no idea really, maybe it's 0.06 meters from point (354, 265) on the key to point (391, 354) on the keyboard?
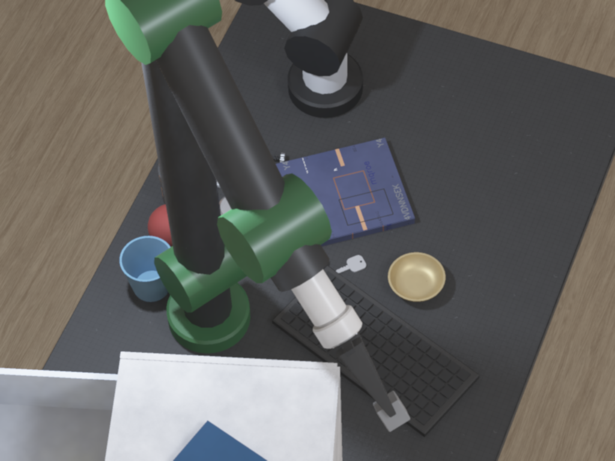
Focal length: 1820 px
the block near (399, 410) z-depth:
2.29 meters
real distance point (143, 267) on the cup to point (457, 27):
1.47 meters
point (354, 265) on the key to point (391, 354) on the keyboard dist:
0.18 meters
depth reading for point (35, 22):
4.14 meters
